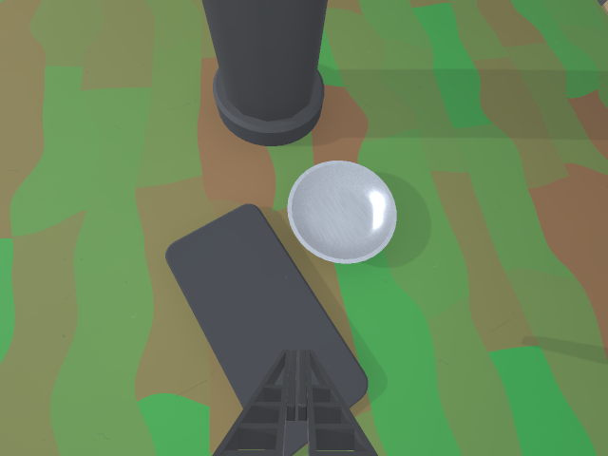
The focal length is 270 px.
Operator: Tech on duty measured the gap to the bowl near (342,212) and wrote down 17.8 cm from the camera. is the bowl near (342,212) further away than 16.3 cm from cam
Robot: yes
